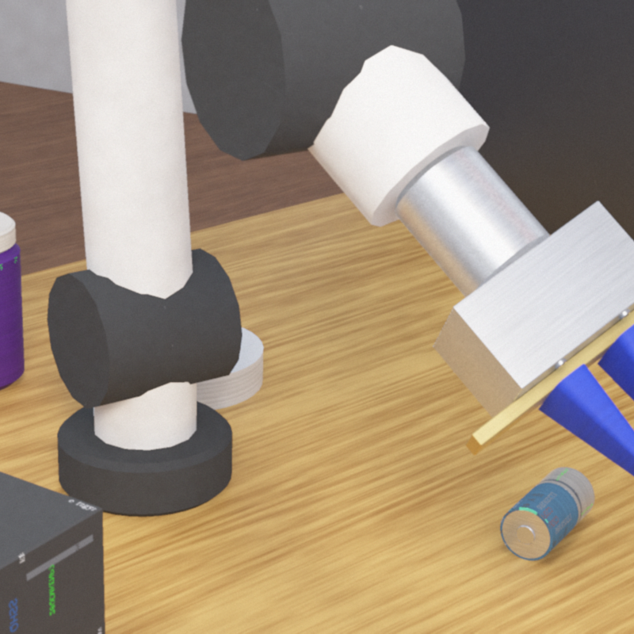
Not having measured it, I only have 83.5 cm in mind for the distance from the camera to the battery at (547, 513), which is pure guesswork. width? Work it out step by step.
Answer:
Distance from the camera ≈ 100.8 cm
Opposite edges: (527, 492), (567, 533)
Size in the image = sqrt((567 - 527)^2 + (533 - 492)^2) = 57 px
Focal length ≈ 1770 px
Actual size = distance from the camera * size in the image / focal length = 100.8 * 57 / 1770 = 3.2 cm
